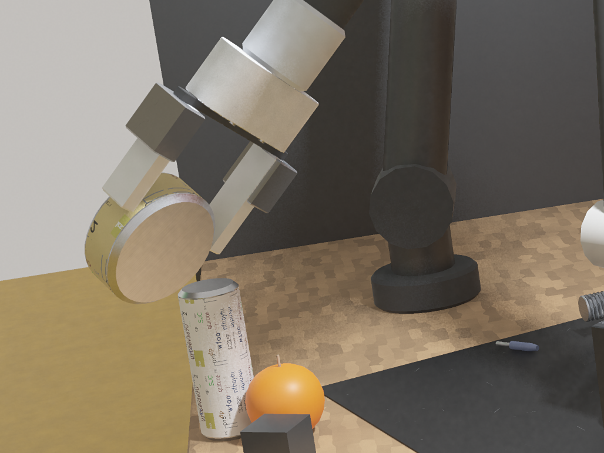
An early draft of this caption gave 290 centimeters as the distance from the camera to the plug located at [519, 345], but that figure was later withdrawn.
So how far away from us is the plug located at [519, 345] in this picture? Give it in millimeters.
1661 millimeters

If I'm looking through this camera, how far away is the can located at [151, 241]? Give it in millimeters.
1144 millimeters

